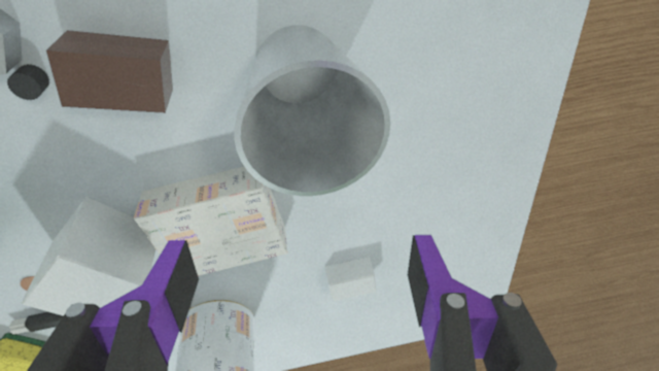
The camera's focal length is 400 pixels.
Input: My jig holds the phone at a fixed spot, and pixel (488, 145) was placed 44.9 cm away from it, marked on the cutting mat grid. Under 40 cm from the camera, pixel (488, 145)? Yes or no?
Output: No.
